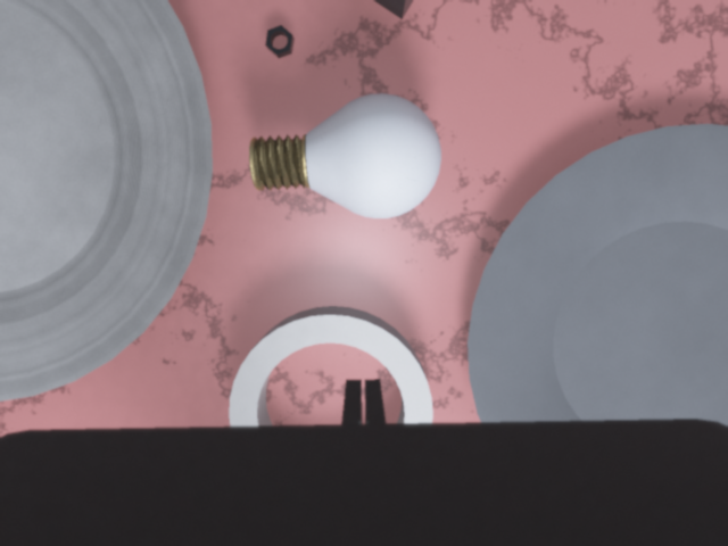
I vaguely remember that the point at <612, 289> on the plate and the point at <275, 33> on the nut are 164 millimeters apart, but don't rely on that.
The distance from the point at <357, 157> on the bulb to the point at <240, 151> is 84 millimeters.
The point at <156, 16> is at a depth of 256 millimeters.
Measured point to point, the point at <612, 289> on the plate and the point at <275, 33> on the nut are 220 millimeters apart.
